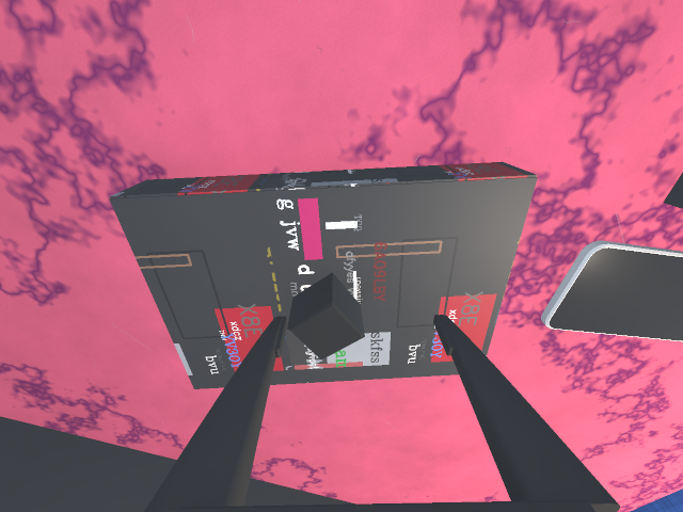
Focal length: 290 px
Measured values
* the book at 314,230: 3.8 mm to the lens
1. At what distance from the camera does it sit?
3.8 mm can't be right. It looks like about 149 mm.
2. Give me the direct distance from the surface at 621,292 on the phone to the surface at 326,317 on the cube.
about 219 mm
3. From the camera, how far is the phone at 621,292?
about 207 mm
